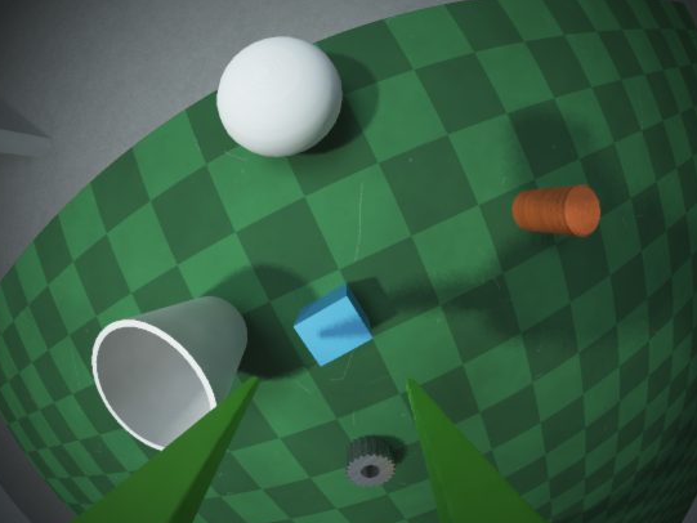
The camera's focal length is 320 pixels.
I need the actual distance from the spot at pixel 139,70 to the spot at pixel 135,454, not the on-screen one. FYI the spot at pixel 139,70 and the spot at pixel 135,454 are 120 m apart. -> I think there's been a mix-up: it looks like 121.2 cm, not 120 m.
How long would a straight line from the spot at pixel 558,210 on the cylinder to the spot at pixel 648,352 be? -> Roughly 24.6 cm in a straight line.
